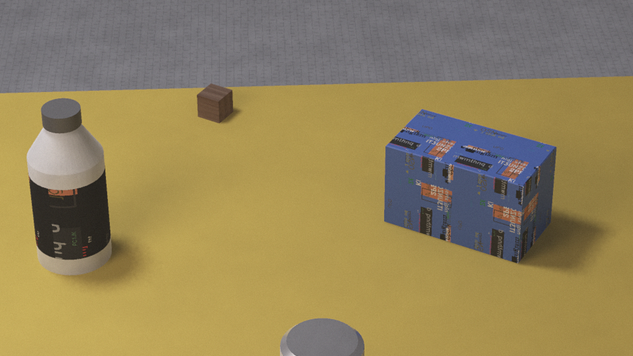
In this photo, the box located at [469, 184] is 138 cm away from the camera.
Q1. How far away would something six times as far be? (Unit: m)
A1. 8.28 meters

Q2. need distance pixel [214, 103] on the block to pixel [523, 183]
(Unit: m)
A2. About 0.32 meters

